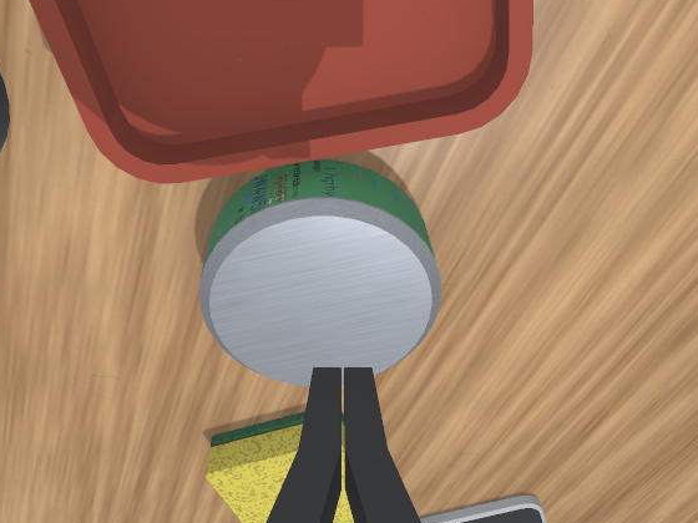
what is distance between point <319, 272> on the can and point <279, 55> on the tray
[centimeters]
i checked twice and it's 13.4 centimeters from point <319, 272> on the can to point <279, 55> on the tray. 13.4 centimeters.
